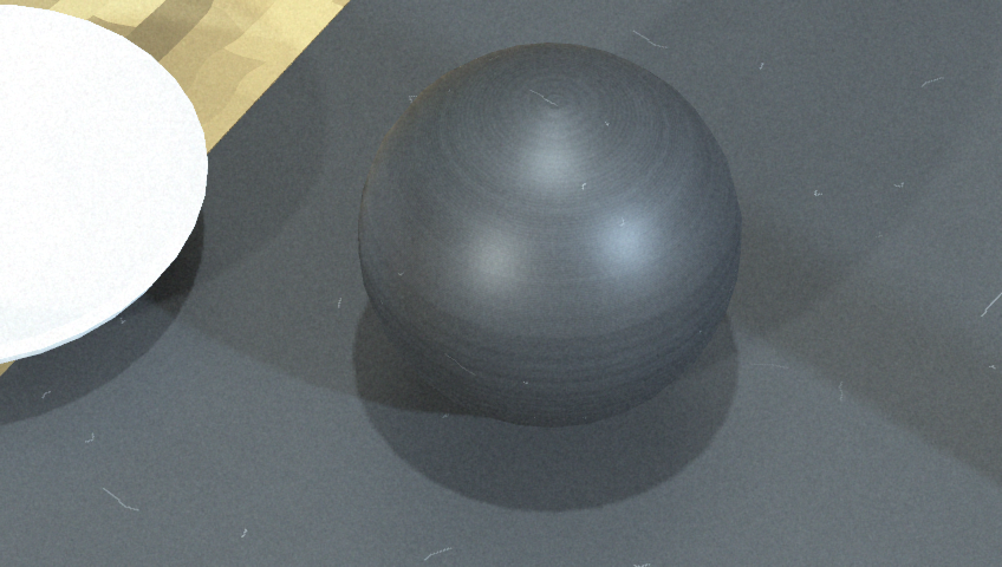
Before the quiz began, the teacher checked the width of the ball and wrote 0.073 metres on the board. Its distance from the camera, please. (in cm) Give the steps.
Physical size ≈ 7.3 cm (as stated)
Endpoints: (358, 235), (741, 235)
Size in pixels = 741 - 358 = 383 px
Focal length ≈ 2990 px
Depth = focal length × physical size / size in pixels = 2990 × 7.3 / 383 = 57.0 cm
